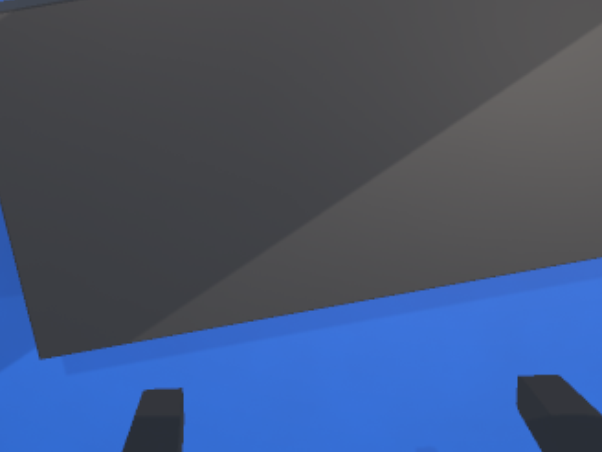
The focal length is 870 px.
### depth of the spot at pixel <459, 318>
0.424 m

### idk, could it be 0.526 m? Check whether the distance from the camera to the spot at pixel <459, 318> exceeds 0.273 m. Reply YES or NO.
YES

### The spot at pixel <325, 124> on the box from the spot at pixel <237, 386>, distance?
0.159 m

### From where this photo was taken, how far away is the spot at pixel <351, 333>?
0.419 m

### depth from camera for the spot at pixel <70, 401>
0.411 m

